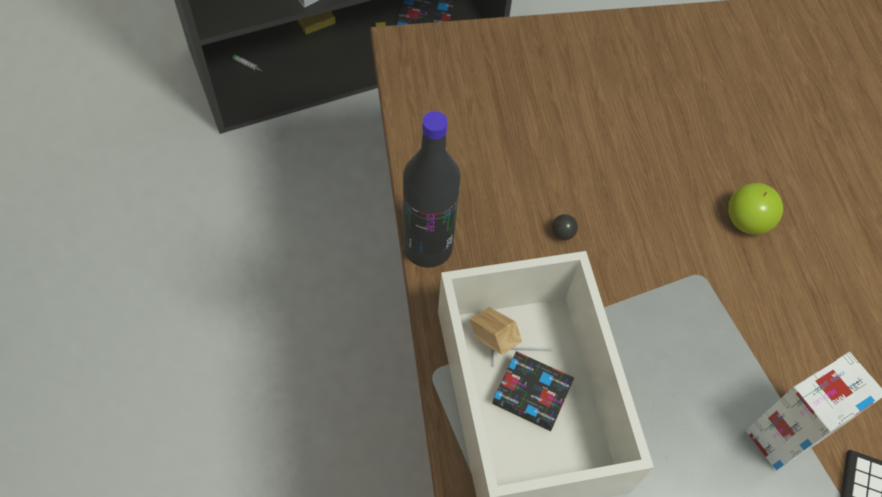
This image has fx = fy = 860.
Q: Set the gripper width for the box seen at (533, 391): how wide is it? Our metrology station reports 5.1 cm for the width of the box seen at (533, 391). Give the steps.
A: Real span ≈ 5.1 cm, as given
No estimate is needed, so the answer is 5.1 cm.
